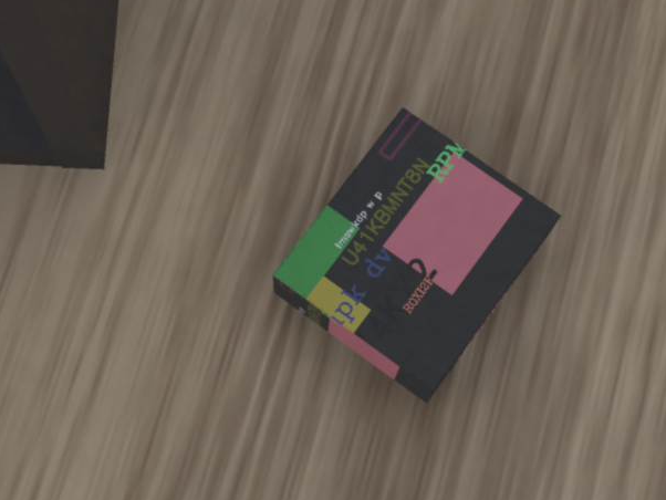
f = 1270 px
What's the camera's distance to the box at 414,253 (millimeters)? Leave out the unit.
461
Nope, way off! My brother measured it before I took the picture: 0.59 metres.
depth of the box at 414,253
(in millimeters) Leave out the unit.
590
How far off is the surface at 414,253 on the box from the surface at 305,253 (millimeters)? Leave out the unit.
50
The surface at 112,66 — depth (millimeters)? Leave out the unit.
647
